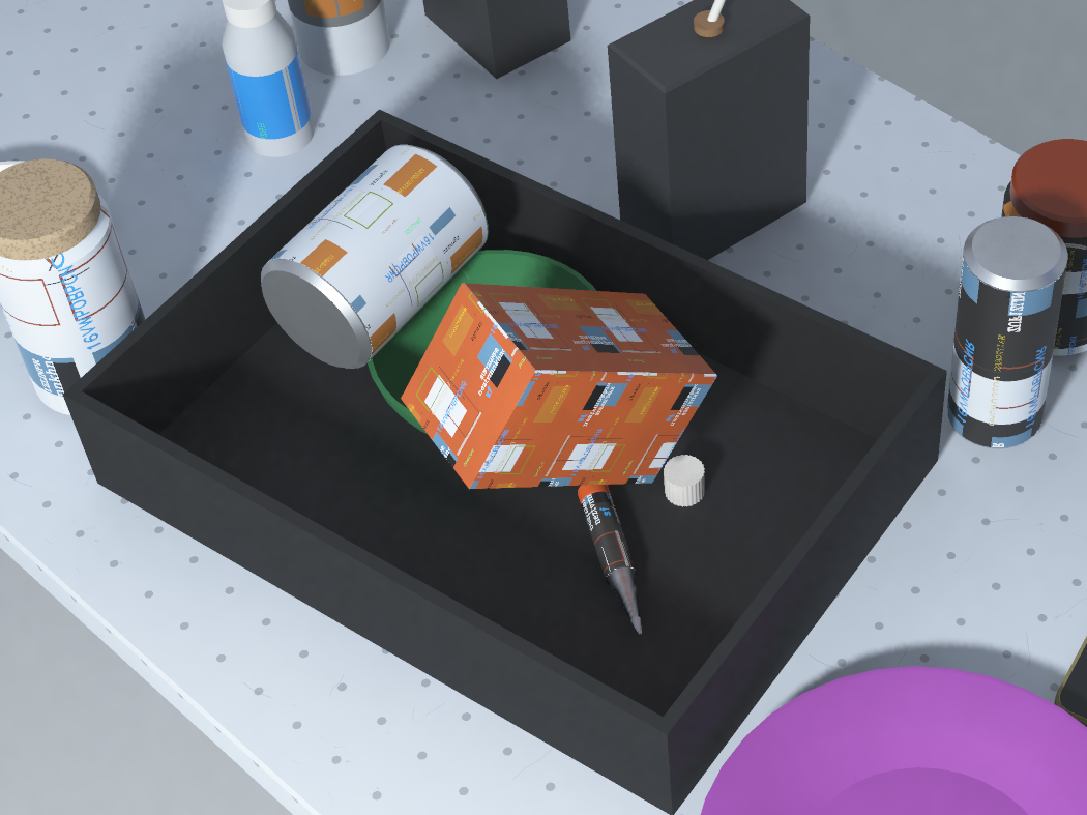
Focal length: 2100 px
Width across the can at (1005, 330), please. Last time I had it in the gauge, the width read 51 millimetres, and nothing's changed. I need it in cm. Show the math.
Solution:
Physical size = 5.1 cm (given)
No estimate is needed, so the answer is 5.1 cm.
